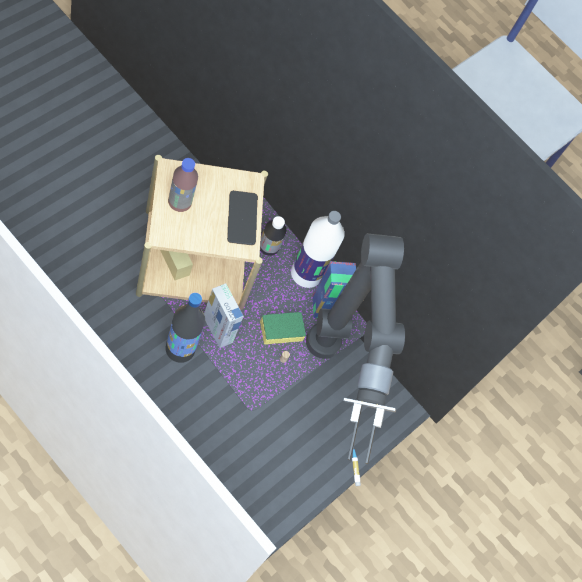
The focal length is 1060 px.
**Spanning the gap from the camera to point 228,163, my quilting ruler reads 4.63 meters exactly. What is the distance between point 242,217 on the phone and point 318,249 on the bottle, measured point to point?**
0.28 meters

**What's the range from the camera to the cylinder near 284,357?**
3.48 meters

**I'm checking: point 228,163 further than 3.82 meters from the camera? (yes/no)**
Yes

